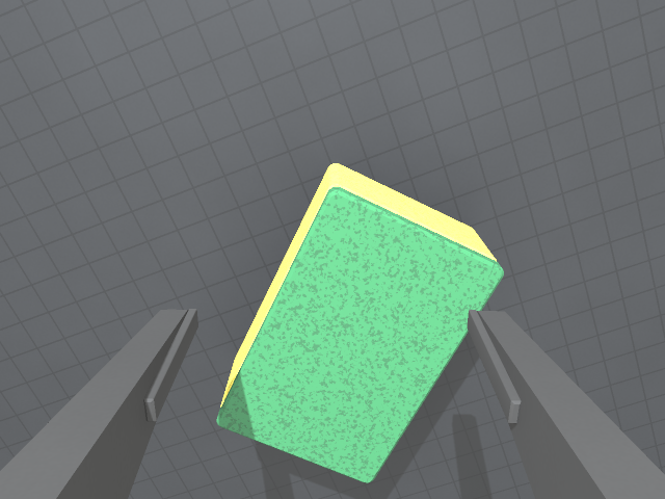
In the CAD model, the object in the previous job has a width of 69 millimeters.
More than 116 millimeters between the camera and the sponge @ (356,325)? Yes.
